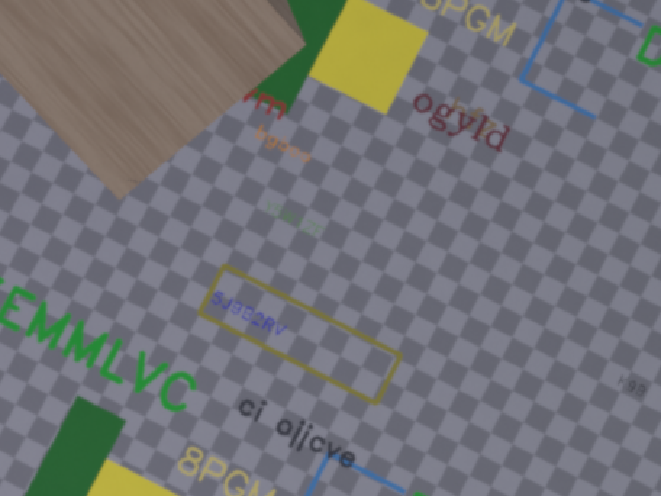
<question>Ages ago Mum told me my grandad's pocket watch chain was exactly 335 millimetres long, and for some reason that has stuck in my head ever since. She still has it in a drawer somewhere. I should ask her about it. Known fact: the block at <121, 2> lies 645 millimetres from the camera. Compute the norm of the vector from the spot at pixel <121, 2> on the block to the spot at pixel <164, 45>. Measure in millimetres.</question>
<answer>~10 millimetres</answer>
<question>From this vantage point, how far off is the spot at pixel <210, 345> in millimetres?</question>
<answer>~1675 millimetres</answer>
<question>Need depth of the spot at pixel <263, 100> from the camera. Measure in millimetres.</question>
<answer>~1696 millimetres</answer>
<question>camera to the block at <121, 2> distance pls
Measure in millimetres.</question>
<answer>645 millimetres</answer>
